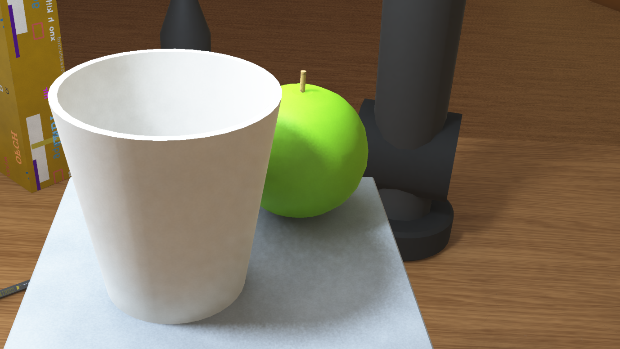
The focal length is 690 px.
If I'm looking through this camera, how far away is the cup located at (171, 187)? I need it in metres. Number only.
0.232
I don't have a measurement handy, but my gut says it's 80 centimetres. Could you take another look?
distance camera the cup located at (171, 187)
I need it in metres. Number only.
0.232
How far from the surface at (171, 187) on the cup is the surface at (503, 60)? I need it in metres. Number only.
2.957
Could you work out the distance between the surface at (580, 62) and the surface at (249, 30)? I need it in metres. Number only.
1.474
